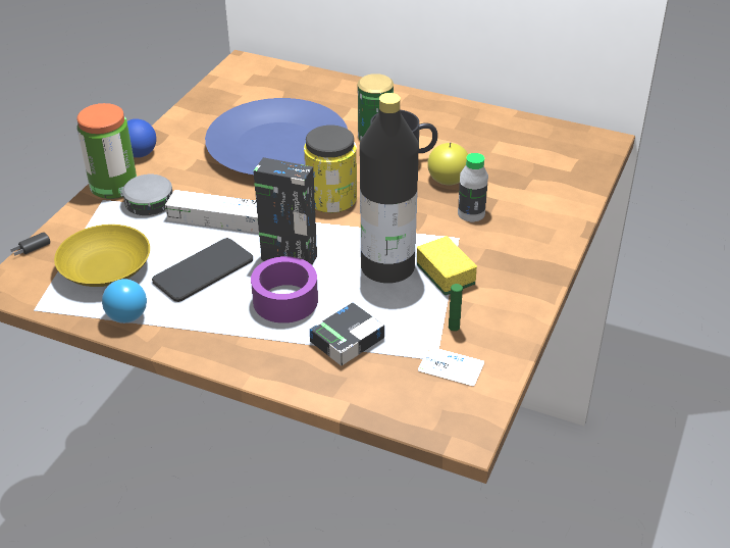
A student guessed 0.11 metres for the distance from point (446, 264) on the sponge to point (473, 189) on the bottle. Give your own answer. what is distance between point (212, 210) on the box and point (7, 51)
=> 2.56 metres.
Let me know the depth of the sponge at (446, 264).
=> 1.64 metres.
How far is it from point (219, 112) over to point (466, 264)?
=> 0.69 metres.
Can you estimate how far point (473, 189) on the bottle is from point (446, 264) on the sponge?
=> 0.17 metres.
